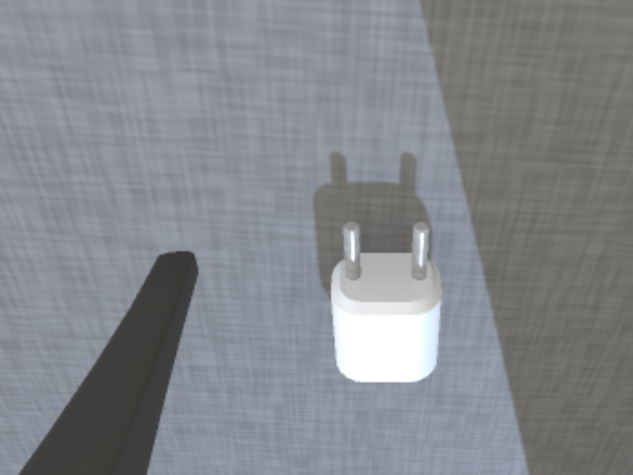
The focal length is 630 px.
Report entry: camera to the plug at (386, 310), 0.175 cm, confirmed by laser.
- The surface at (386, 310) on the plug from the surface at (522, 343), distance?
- 0.069 m
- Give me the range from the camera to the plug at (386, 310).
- Roughly 0.175 m. The 0.175 cm figure must have the wrong number or unit.
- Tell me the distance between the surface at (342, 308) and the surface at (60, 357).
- 0.118 m
